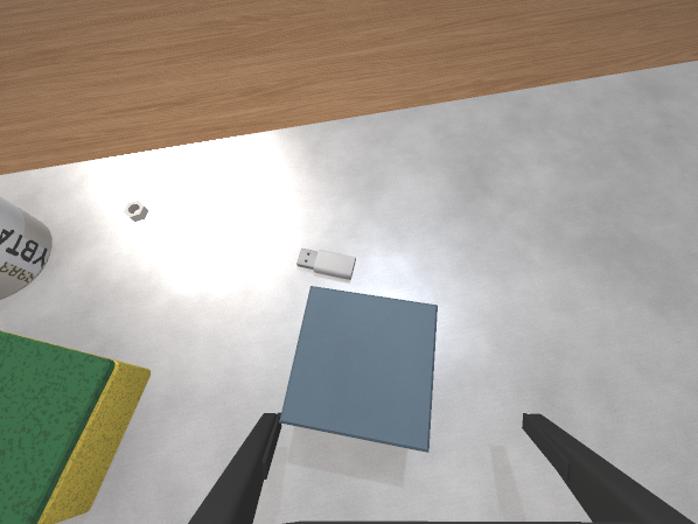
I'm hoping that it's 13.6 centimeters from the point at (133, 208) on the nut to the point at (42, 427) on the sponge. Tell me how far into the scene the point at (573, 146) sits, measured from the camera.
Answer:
Approx. 26.4 centimeters
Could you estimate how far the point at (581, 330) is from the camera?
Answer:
Approx. 20.4 centimeters
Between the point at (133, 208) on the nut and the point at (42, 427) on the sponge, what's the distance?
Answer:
Approx. 15 centimeters
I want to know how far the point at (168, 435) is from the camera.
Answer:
Approx. 18.5 centimeters
